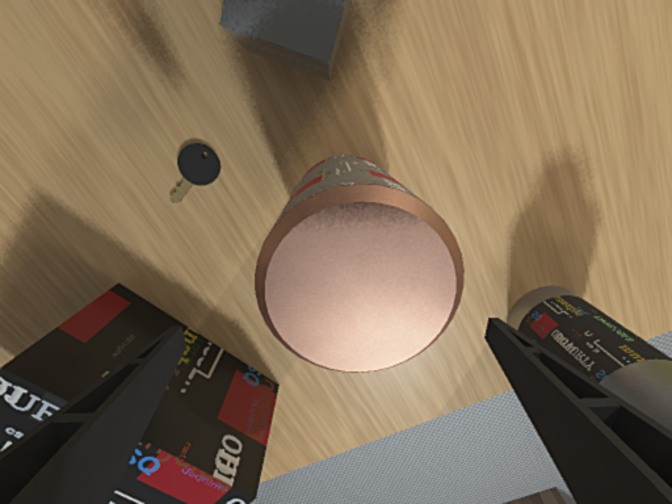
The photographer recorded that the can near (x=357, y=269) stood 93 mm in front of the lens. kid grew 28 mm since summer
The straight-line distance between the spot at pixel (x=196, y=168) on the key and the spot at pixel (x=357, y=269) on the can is 150 mm.
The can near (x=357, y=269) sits 93 mm from the camera.
